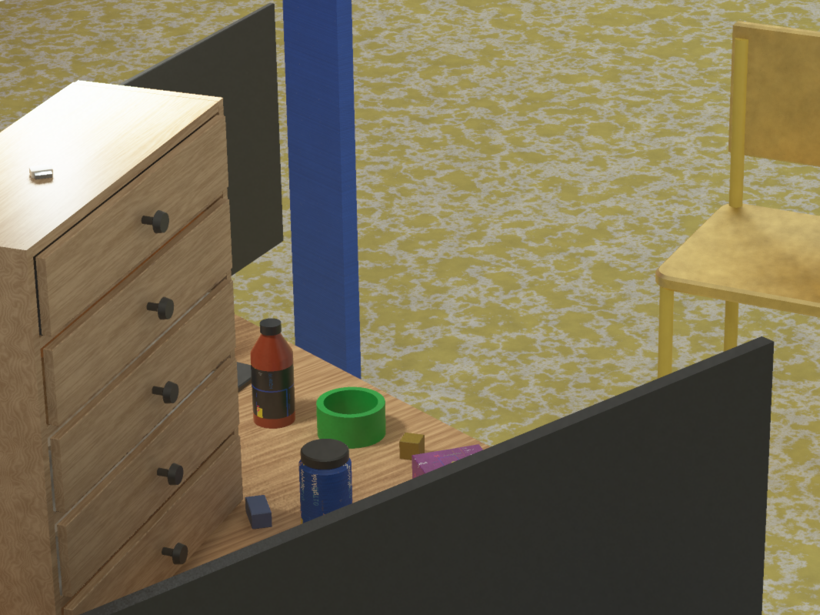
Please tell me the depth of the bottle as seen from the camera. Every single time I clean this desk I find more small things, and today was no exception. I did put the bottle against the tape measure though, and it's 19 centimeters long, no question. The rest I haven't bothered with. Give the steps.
Physical size = 19.0 cm (given)
Edges: (270, 318), (274, 428)
Size in pixels = √((274 - 270)² + (428 - 318)²) = 110 px
Focal length ≈ 2690 px
Depth = focal length × physical size / size in pixels = 2690 × 19.0 / 110 = 464.6 cm
